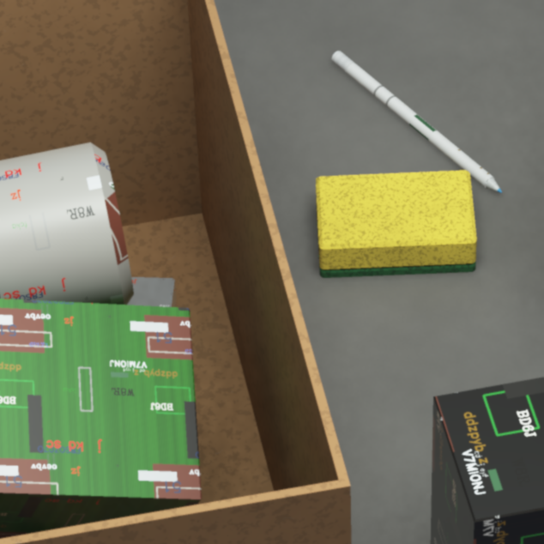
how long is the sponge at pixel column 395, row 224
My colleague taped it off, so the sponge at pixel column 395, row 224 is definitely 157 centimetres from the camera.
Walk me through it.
Distance = 157.0 cm (from the question)
Edges: (318, 227), (474, 220)
Apparent size = sqrt((474 - 318)^2 + (227 - 220)^2) = 156 px
Focal length ≈ 2890 px
Real size = distance * apparent size / focal length = 157.0 * 156 / 2890 = 8.5 cm
